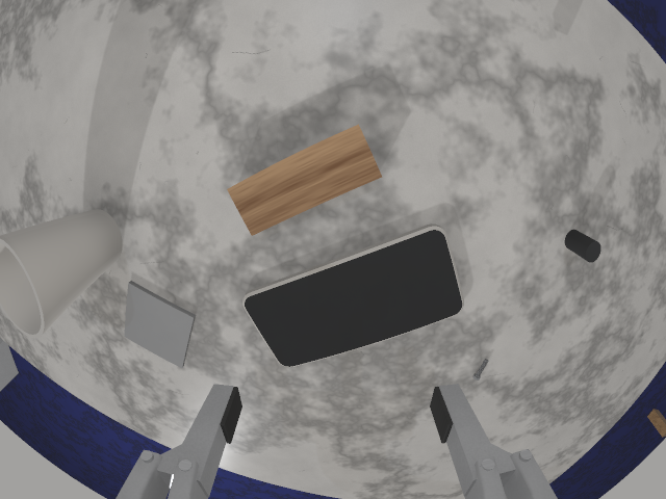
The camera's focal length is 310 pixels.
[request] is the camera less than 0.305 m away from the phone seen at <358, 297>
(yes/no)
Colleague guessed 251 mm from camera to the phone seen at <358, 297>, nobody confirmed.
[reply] Yes.
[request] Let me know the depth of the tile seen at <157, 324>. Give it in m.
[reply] ~0.23 m.
